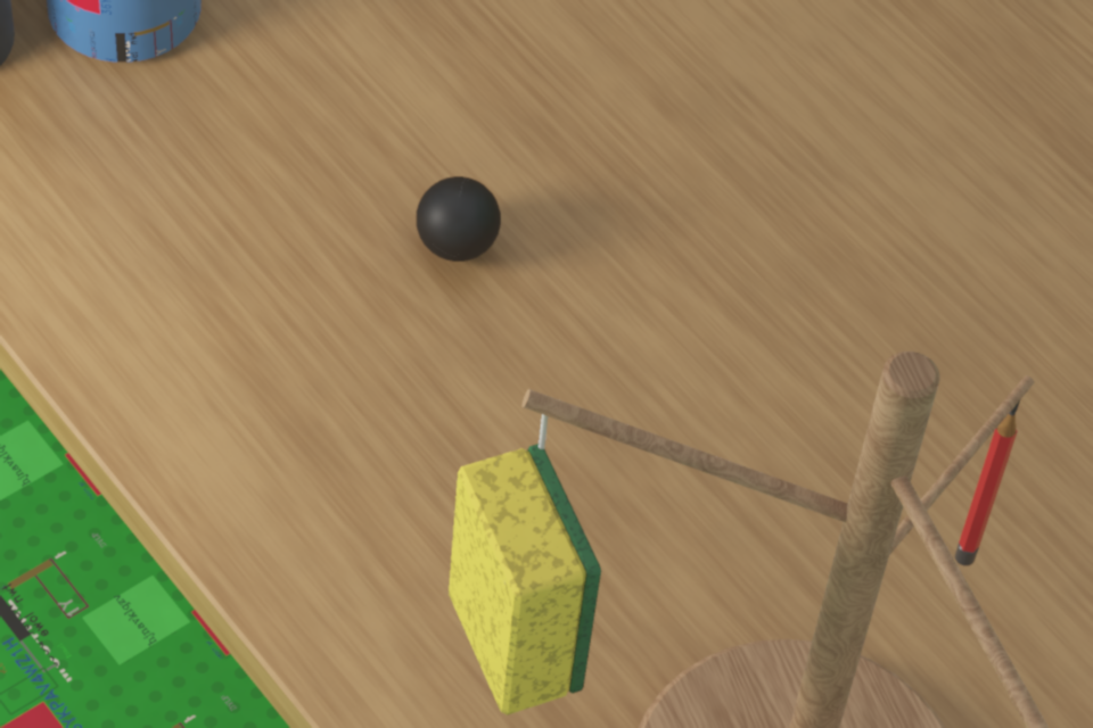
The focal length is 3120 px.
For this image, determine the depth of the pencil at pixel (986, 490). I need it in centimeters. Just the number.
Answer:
136
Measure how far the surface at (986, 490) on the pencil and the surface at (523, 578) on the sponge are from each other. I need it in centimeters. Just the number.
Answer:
27.4
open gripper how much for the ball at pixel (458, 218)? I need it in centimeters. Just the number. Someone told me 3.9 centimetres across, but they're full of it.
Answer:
4.2
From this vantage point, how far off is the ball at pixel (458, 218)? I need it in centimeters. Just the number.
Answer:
154
